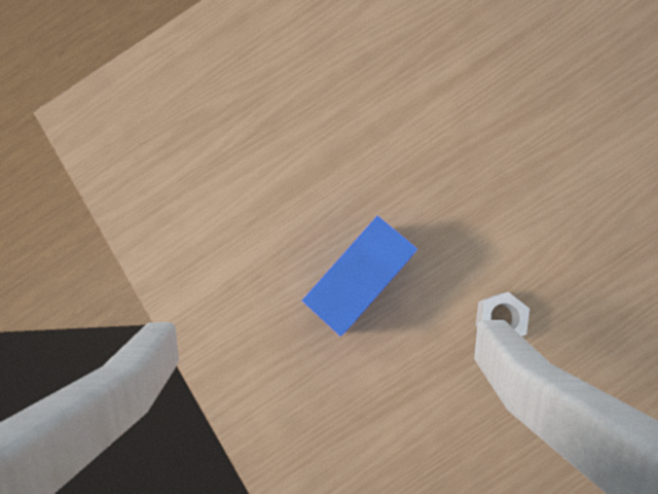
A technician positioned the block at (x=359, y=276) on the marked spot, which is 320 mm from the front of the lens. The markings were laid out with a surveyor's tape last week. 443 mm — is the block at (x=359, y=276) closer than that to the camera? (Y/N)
Y
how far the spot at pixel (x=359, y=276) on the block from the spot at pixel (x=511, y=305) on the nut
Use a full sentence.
Taking depth into account, the spot at pixel (x=359, y=276) on the block and the spot at pixel (x=511, y=305) on the nut are 128 mm apart.
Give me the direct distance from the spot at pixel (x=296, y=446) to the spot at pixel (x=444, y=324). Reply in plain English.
Straight-line distance, the spot at pixel (x=296, y=446) to the spot at pixel (x=444, y=324): 160 mm.
